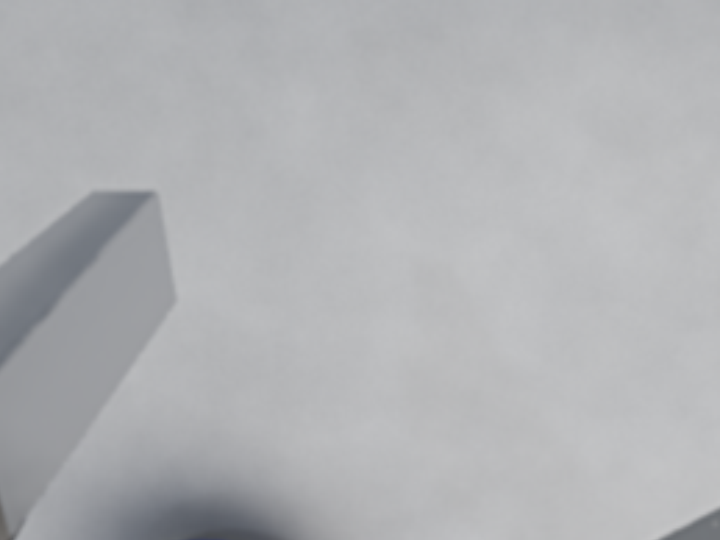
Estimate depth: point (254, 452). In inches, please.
Approximately 10.2 inches

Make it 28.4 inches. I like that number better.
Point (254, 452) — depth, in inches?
Approximately 10.2 inches

